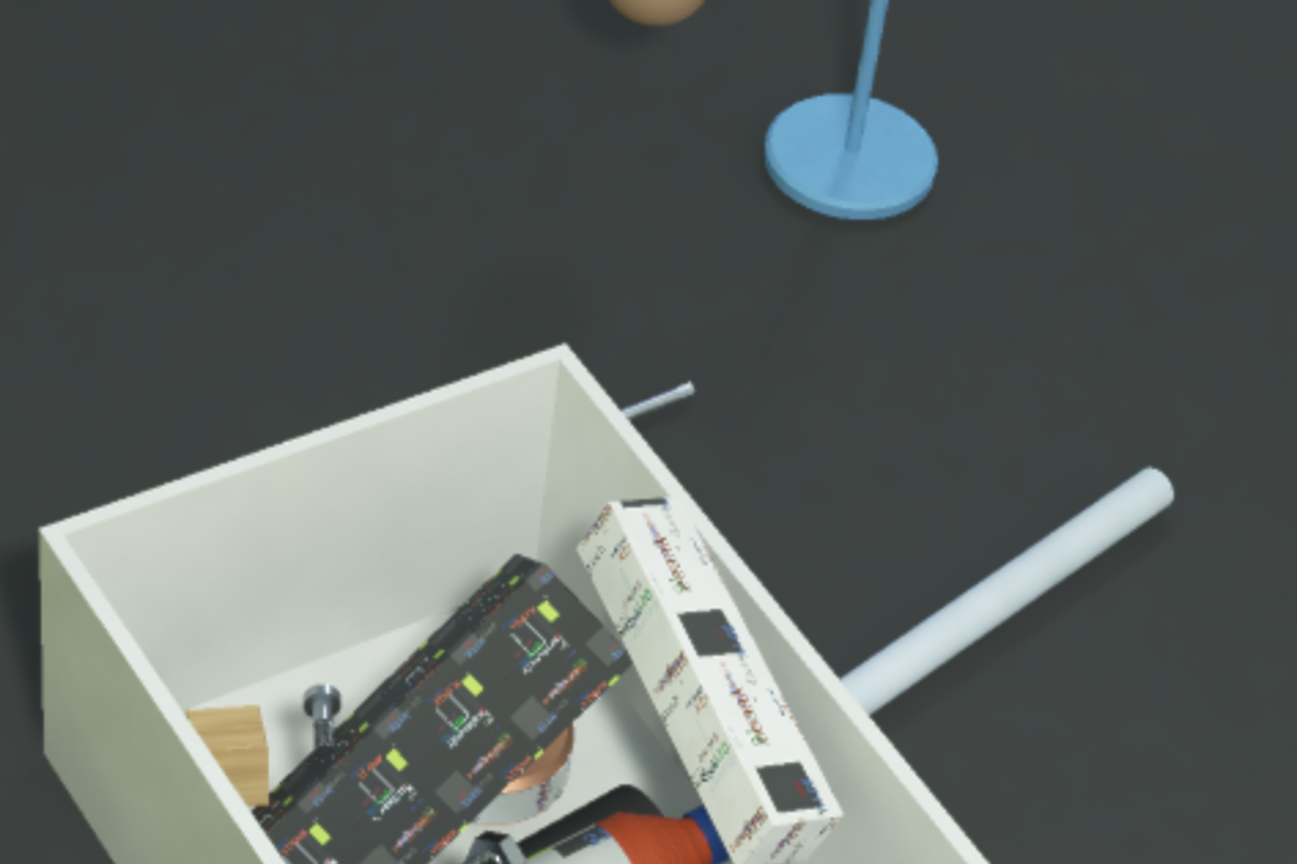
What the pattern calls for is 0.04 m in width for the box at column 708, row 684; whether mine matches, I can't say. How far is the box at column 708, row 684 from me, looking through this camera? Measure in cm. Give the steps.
Physical size ≈ 5.6 cm
Opposite edges: (655, 706), (758, 655)
Apparent size = √((758 − 655)² + (706 − 655)²) = 115 px
Focal length ≈ 3860 px
Depth = focal length × physical size / apparent size = 3860 × 5.6 / 115 = 188.0 cm
